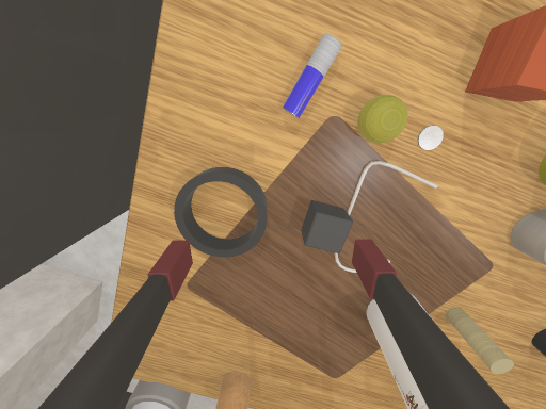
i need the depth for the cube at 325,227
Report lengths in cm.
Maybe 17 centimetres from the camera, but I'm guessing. 22.1 centimetres, roughly.
